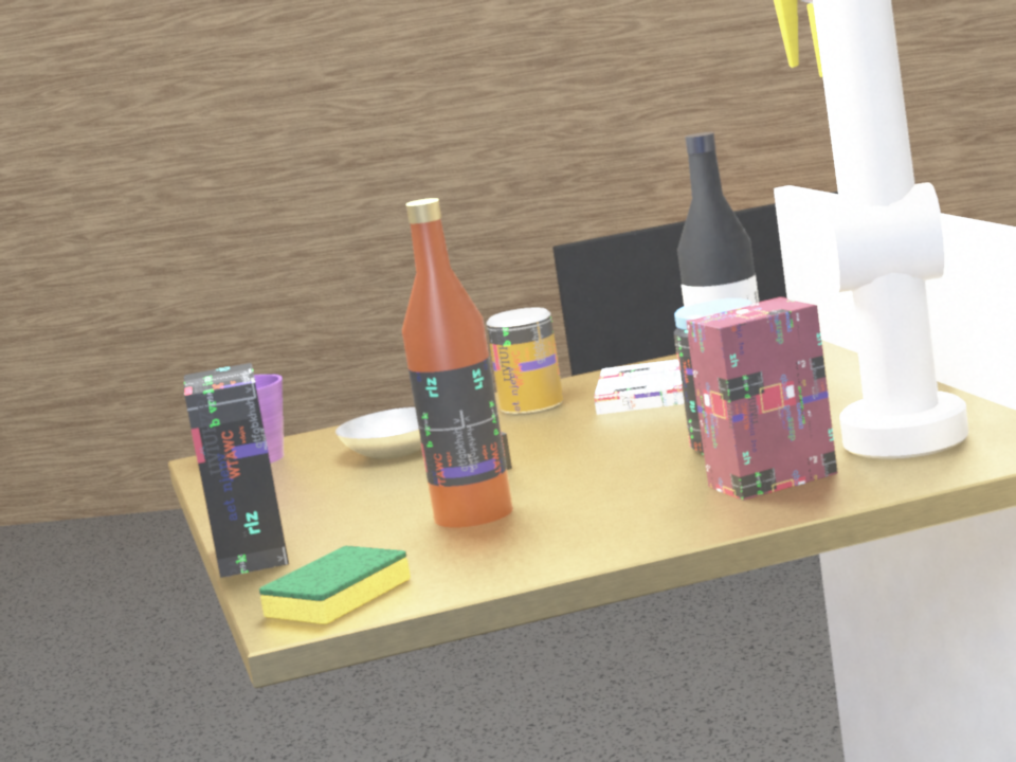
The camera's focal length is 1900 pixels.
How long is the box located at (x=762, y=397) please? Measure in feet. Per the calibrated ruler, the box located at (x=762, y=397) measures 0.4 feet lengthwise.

0.4 feet.

